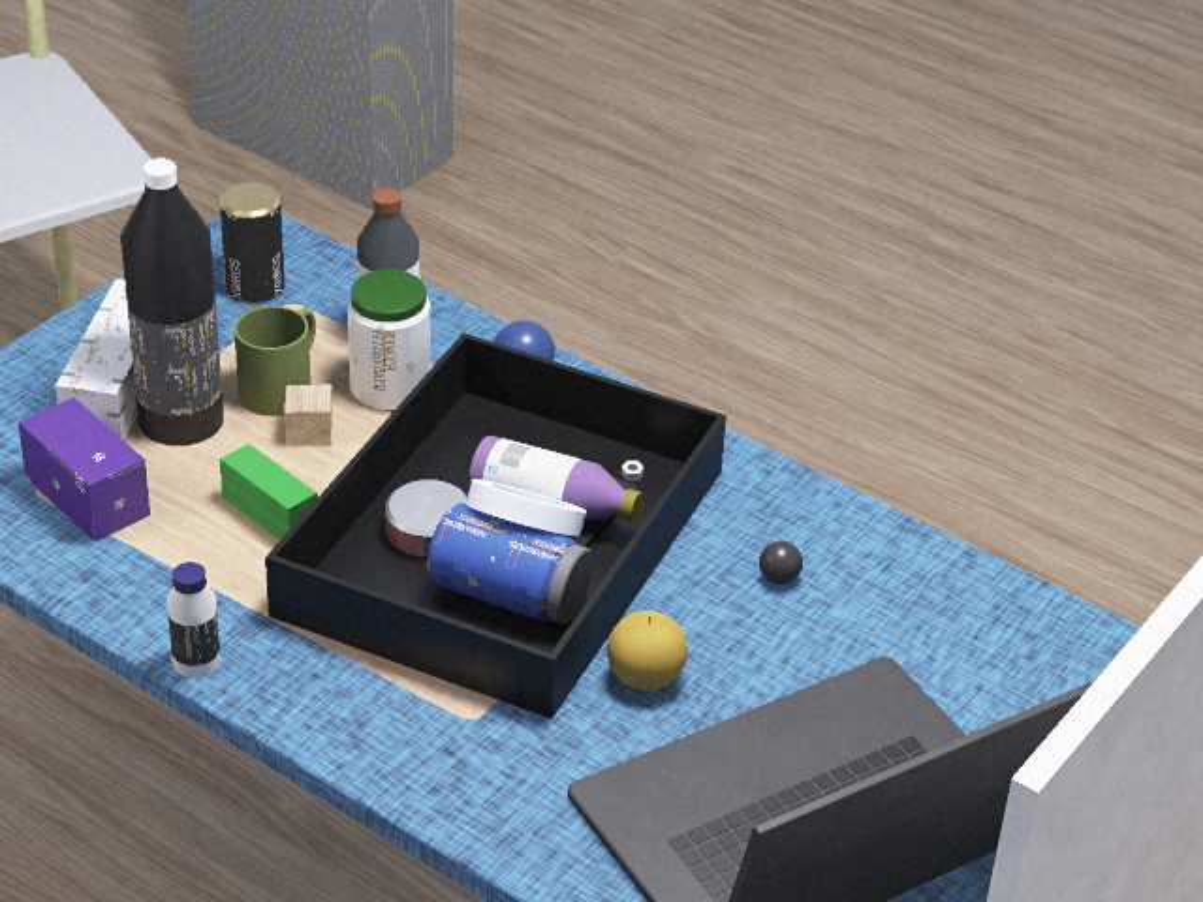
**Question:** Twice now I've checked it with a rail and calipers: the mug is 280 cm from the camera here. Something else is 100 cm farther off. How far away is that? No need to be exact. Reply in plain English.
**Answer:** Going by the figure you gave, it's 380 cm.

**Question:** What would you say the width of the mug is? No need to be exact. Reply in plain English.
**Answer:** 8 cm wide.

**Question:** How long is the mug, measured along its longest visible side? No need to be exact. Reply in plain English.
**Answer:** 13 cm.

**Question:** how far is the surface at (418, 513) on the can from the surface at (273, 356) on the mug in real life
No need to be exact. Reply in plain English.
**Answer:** It comes to 28 cm.

